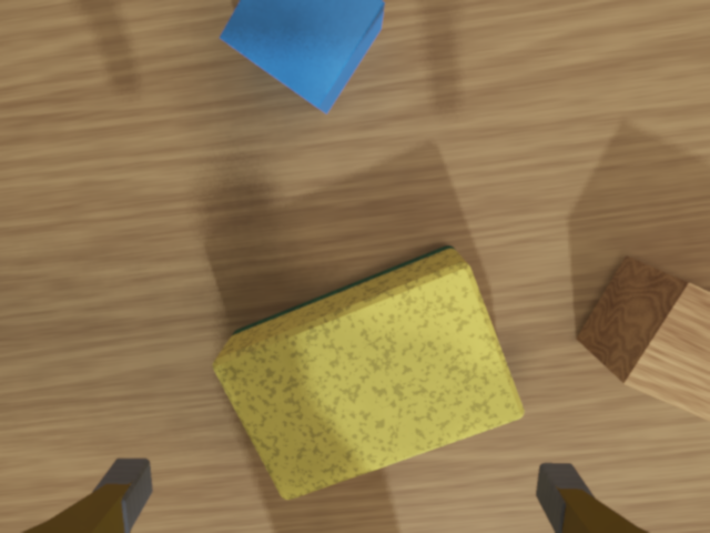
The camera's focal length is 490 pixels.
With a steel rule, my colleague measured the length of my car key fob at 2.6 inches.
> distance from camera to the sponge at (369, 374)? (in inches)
Roughly 7.2 inches
